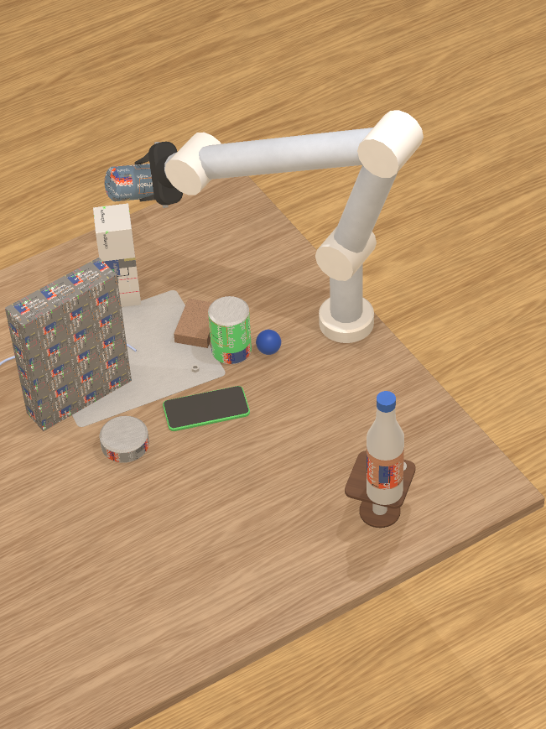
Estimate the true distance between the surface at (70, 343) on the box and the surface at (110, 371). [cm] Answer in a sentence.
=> The distance is about 14 cm.
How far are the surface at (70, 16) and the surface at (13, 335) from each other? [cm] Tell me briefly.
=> Looks like 238 cm.
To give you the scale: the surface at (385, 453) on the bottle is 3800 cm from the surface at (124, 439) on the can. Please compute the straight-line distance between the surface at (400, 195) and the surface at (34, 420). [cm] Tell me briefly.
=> approx 173 cm
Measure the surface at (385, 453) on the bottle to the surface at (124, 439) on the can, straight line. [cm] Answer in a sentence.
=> About 52 cm, going by the photo. Is 3800 cm a typo?
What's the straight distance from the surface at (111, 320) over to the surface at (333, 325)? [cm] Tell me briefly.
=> About 43 cm.
